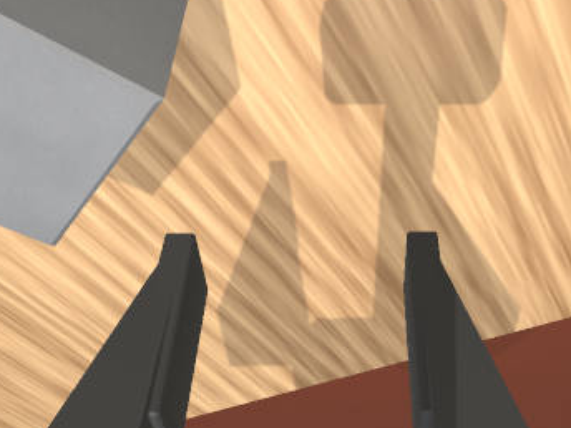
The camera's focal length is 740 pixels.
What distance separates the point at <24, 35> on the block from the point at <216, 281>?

around 19.8 cm

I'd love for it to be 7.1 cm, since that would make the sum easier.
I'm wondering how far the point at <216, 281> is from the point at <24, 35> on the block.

around 19.8 cm

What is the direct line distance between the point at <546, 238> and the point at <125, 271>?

around 18.1 cm

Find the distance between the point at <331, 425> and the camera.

around 174.5 cm

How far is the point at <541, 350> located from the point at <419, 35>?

around 138 cm

